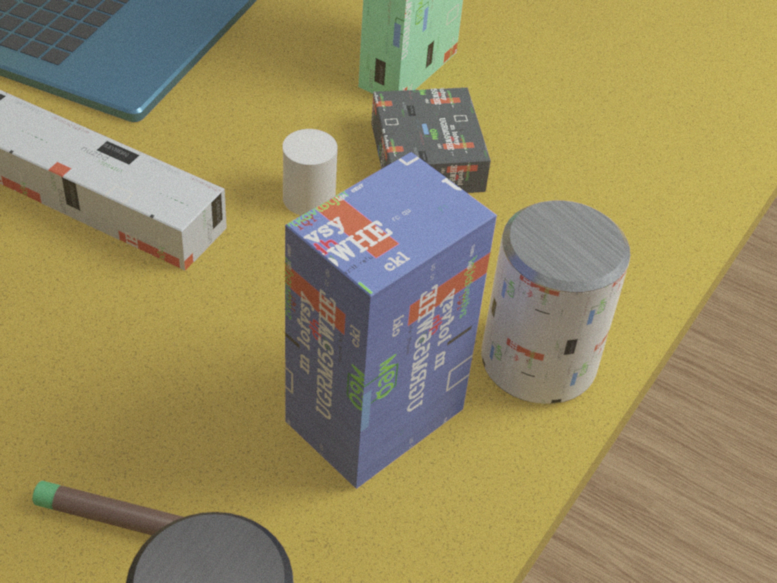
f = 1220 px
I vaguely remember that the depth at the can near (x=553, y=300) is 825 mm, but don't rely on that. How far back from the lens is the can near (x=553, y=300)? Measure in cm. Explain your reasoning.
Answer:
True size ≈ 7.2 cm
Edge pixels: (492, 284), (612, 319)
Apparent size = √((612 - 492)² + (319 - 284)²) = 125 px
Distance from the camera = focal length × true size / apparent size = 1220 × 7.2 / 125 = 70.3 cm
